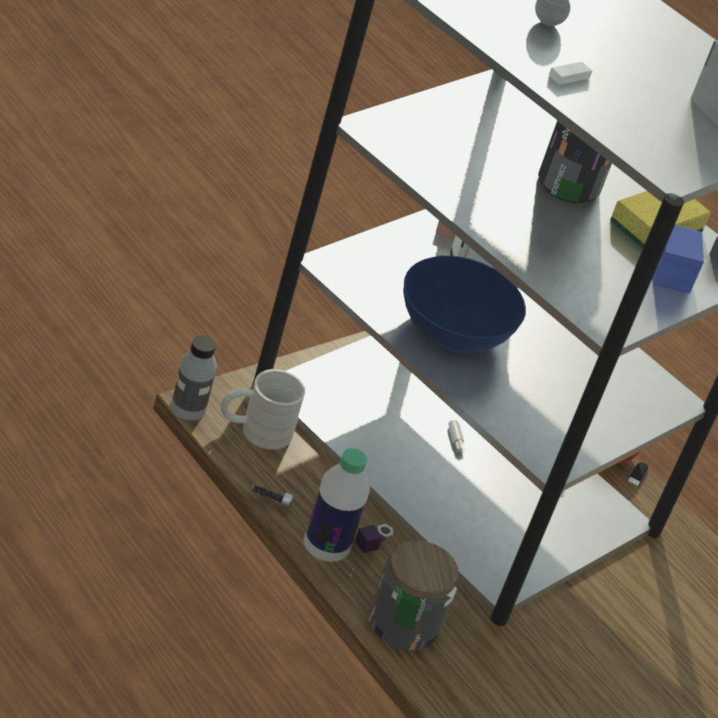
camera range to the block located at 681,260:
7.3 ft
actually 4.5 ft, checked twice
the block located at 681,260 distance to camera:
4.5 ft
